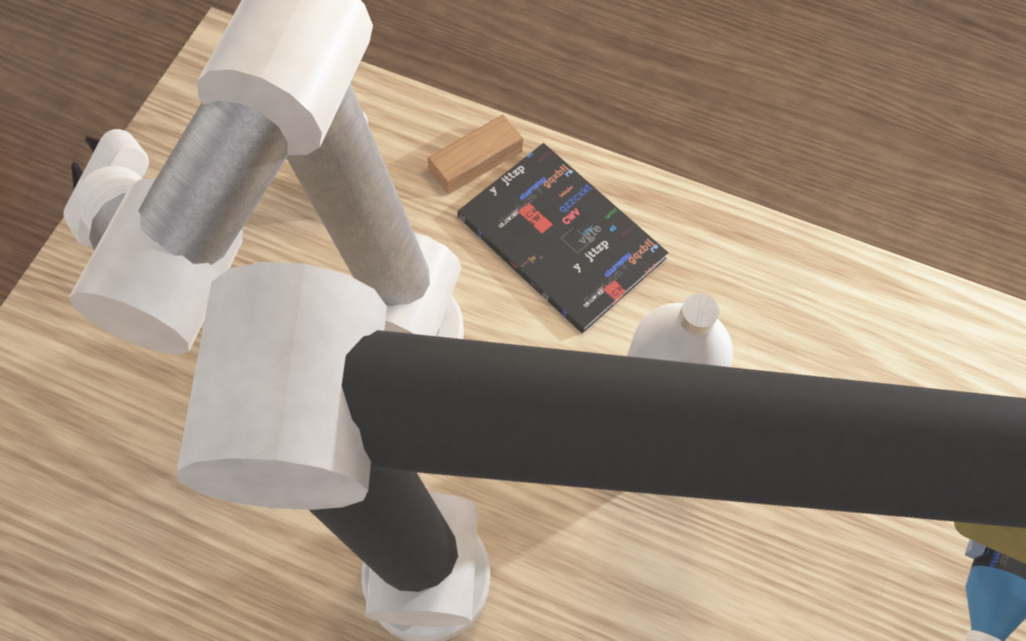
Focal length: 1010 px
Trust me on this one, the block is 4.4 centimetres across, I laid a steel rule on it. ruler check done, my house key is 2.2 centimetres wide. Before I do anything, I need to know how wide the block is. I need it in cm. 4.4 centimetres
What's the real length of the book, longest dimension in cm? 18.5 centimetres
